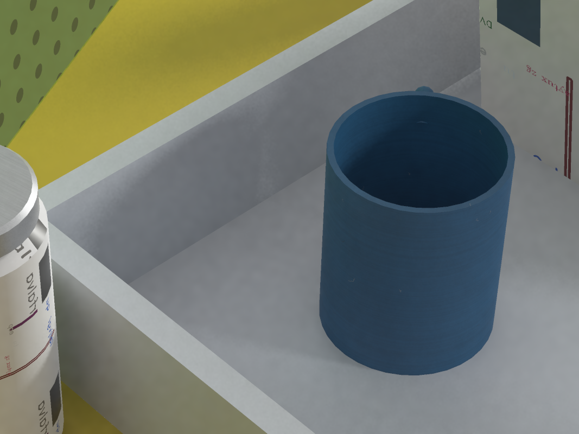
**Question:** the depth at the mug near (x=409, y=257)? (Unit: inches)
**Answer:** 33 in

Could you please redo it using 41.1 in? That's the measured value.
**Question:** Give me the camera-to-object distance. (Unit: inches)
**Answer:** 41.1 in

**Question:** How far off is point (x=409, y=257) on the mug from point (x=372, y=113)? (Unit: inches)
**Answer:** 3.7 in

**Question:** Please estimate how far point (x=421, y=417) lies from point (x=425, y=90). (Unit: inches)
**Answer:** 7.3 in

